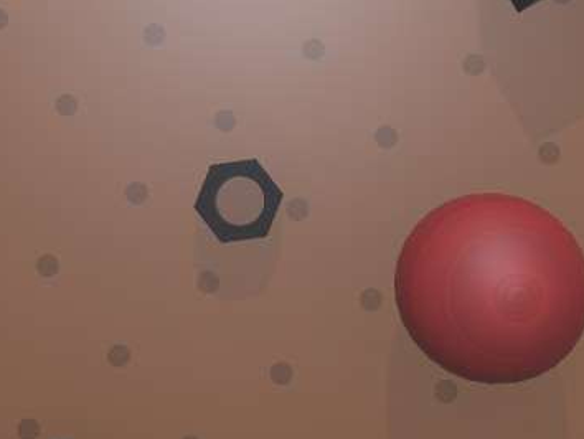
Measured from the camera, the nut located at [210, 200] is 10 inches away.
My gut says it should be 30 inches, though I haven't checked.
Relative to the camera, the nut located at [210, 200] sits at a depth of 10 inches.
